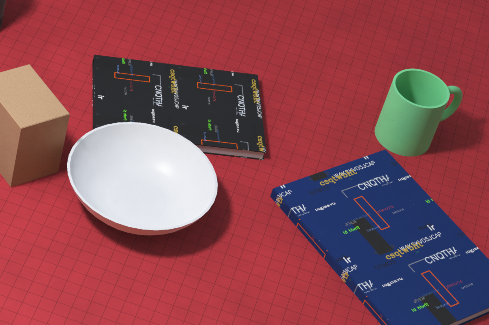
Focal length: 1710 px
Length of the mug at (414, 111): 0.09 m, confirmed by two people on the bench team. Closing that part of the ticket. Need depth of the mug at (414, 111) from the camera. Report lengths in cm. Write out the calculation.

Real size ≈ 9.0 cm, as given
Edge pixels: (395, 153), (434, 75)
Apparent size = √((434 - 395)² + (153 - 75)²) = 87 px
Depth = focal length · real size / apparent size = 1710 · 9.0 / 87 = 176.9 cm
